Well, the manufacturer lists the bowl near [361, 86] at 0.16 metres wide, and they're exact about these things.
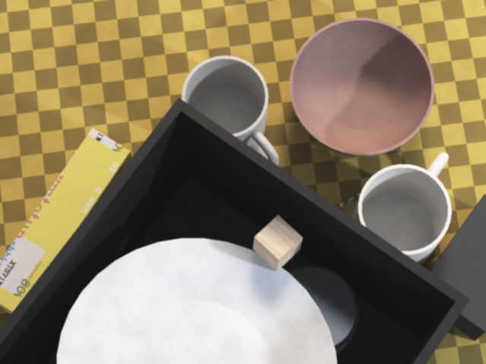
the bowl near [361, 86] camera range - 1.52 metres
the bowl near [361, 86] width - 0.16 metres
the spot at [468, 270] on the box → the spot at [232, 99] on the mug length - 0.33 metres
